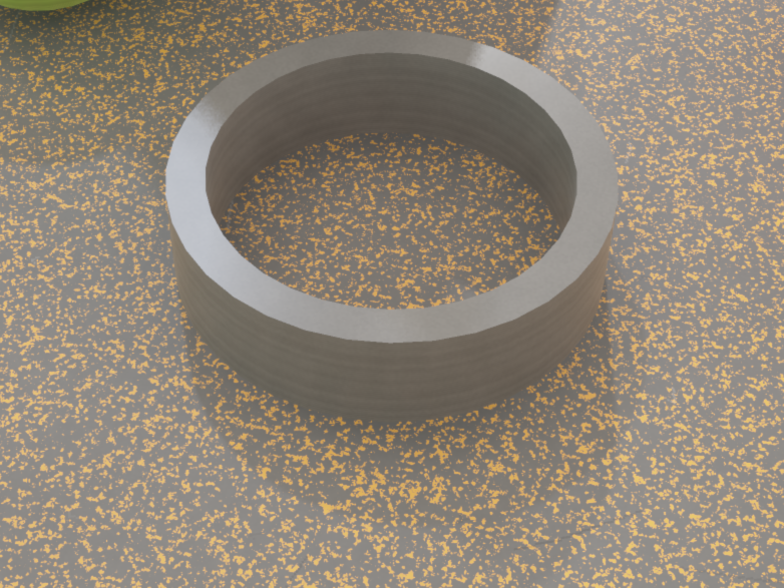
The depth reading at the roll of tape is 28 centimeters.
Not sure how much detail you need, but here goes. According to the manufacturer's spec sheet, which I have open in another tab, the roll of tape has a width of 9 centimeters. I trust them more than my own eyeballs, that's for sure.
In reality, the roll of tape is 9 centimeters wide.
